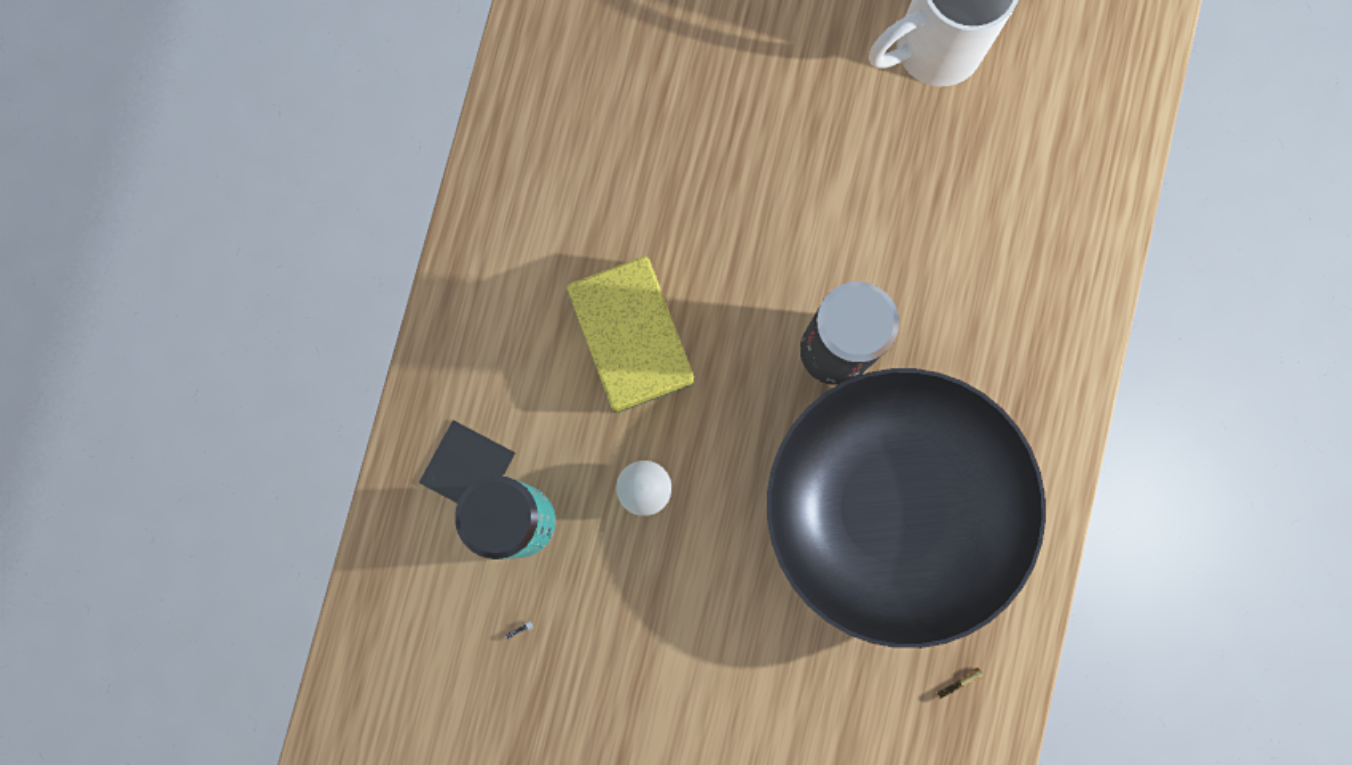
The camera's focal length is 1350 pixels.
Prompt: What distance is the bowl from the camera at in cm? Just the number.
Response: 98.7

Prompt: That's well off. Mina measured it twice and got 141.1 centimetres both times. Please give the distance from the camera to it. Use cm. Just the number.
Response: 141.1

